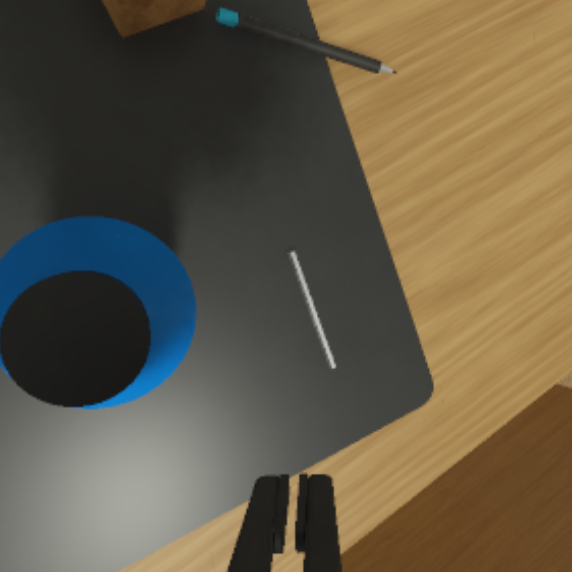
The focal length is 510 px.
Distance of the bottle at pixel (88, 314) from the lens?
~11.8 centimetres.
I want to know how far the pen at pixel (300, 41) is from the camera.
~28.4 centimetres.
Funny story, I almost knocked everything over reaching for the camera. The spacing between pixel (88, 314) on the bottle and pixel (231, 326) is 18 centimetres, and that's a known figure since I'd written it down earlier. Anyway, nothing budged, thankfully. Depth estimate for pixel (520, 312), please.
~35.4 centimetres.
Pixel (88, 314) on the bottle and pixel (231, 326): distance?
18 centimetres.
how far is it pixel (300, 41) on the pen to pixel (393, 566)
~67.6 centimetres.
